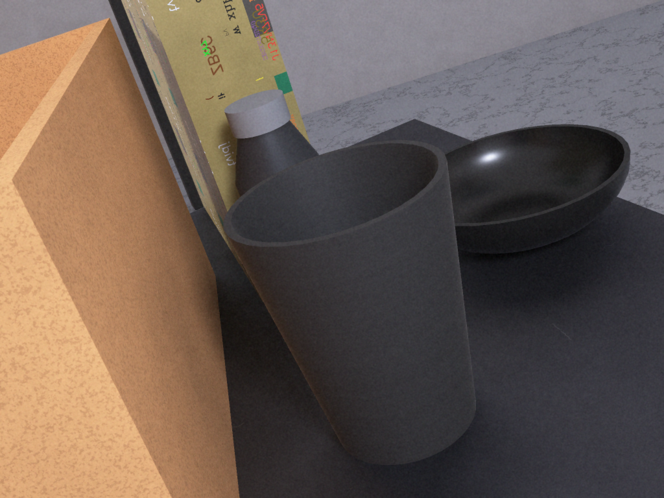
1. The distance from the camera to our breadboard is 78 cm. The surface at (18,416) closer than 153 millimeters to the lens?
No
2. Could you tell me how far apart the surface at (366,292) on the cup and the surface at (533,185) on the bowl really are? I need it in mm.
249 millimeters
